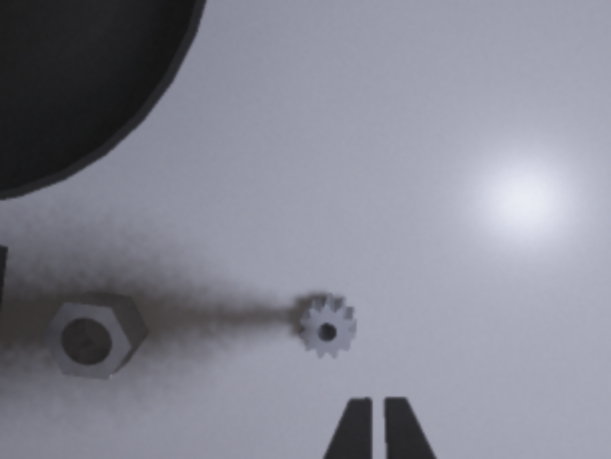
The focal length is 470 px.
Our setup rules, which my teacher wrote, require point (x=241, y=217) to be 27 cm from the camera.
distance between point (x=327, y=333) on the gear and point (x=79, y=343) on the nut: 10.9 cm.
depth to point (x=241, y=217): 21.4 cm.
